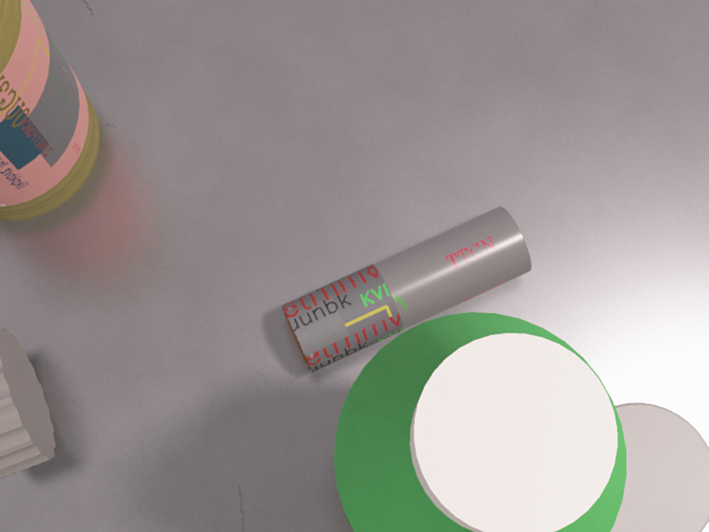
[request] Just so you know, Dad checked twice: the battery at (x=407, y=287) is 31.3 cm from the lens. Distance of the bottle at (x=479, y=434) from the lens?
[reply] That's 16.6 cm.
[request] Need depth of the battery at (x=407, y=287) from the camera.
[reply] The camera is 31.3 cm from the battery at (x=407, y=287).
